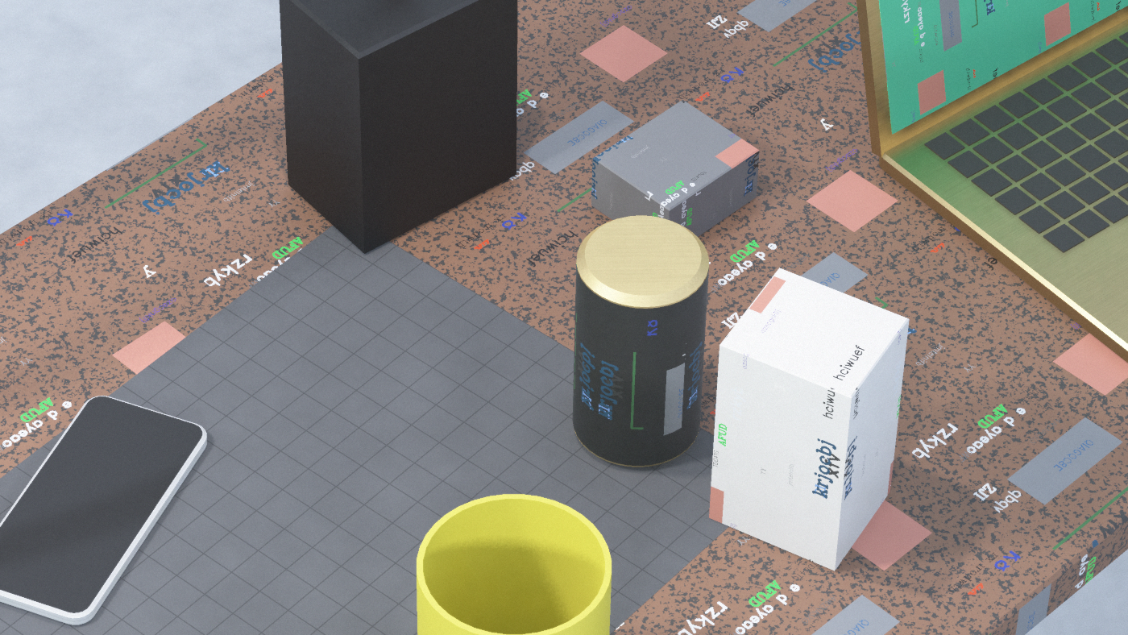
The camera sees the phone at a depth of 1.89 m.
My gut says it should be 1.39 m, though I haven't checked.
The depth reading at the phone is 1.89 m.
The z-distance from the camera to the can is 1.86 m.
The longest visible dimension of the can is 0.13 m.
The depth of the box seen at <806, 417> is 1.82 m.
